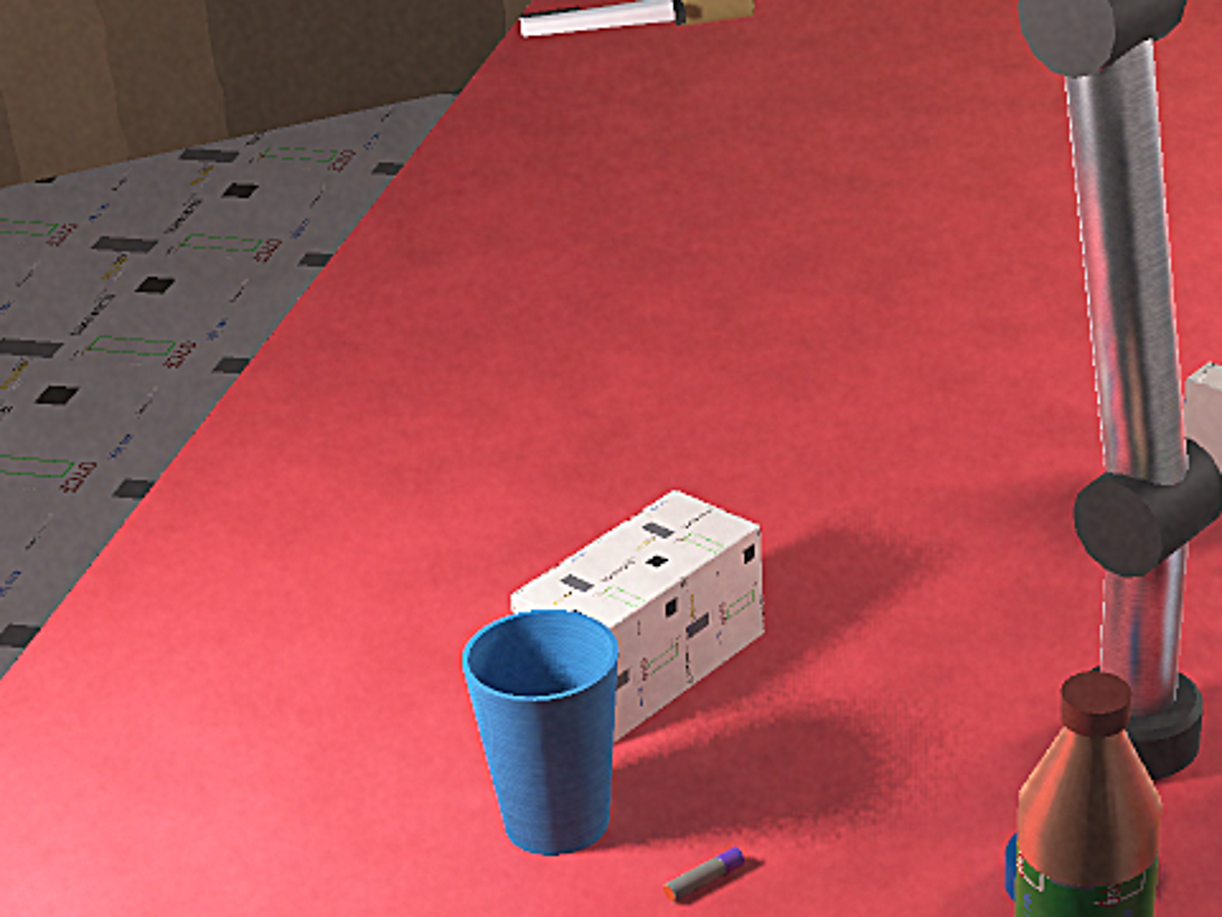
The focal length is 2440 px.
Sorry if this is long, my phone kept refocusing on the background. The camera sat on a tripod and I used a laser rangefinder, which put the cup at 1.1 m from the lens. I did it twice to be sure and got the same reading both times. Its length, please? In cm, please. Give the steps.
Distance ≈ 110.0 cm (given)
Edge pixels: (539, 610), (539, 854)
Size in pixels = 854 − 610 = 244 px
Real size = distance × size in pixels ÷ focal length = 110.0 × 244 ÷ 2440 = 11.0 cm
